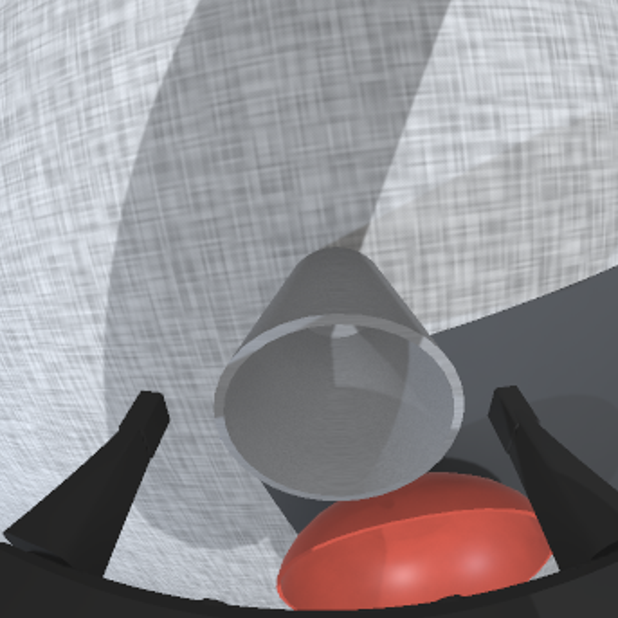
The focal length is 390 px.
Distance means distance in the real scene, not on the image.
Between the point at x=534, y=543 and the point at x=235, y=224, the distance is 298 mm.
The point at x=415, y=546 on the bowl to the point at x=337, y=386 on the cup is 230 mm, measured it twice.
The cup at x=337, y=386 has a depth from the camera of 182 mm.
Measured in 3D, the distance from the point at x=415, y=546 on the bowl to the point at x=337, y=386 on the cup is 230 mm.
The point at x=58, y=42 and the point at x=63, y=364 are 215 mm apart.
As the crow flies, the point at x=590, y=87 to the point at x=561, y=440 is 253 mm.
